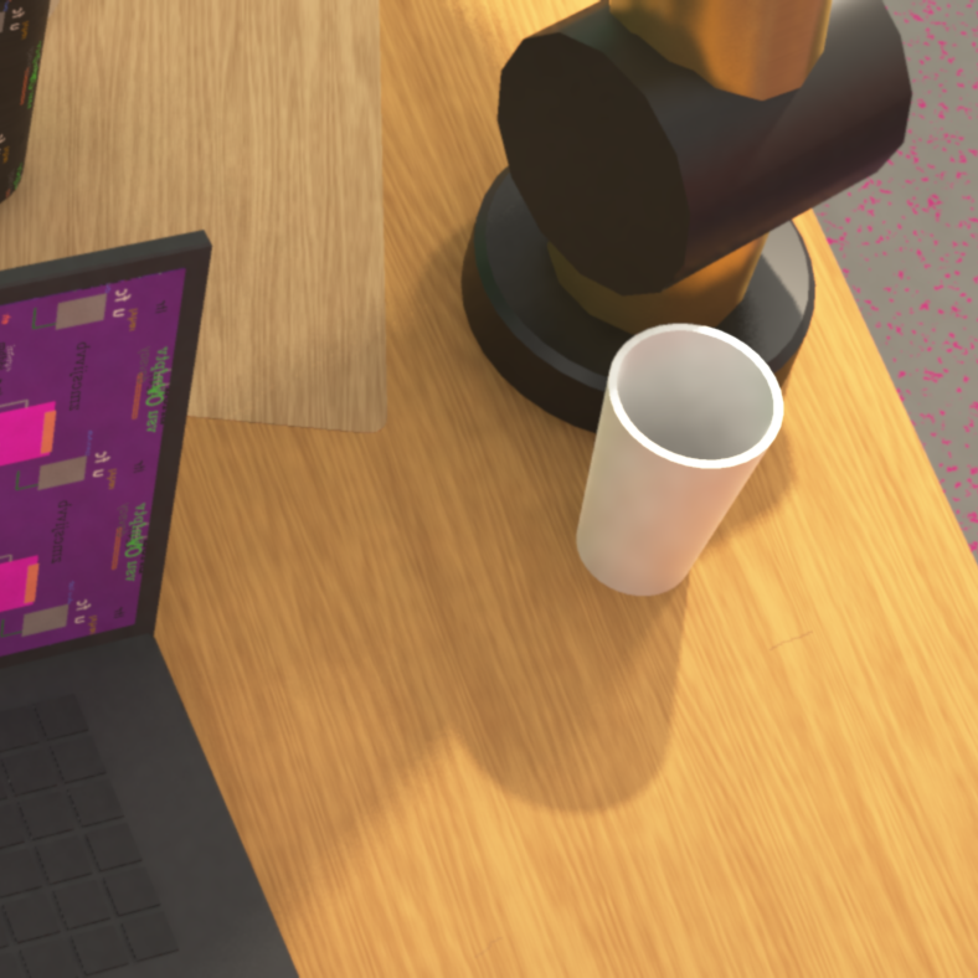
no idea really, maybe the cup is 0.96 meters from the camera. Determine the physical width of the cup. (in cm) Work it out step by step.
Depth ≈ 143.9 cm
Endpoints: (594, 445), (748, 477)
Apparent size = √((748 - 594)² + (477 - 445)²) = 157 px
Focal length ≈ 3840 px
Physical size = depth · apparent size / focal length = 143.9 · 157 / 3840 = 5.9 cm
